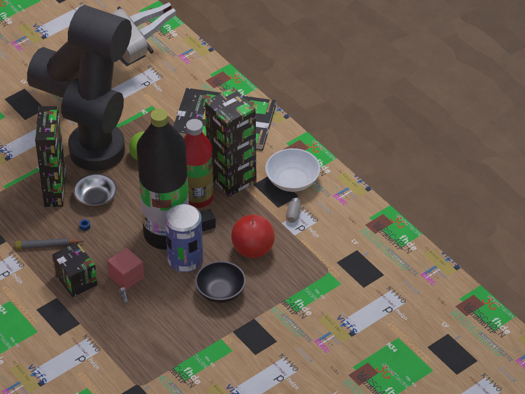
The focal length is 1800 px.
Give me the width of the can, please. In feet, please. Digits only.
0.2

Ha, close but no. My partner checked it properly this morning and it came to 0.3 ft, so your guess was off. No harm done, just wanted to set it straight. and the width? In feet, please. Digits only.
0.3

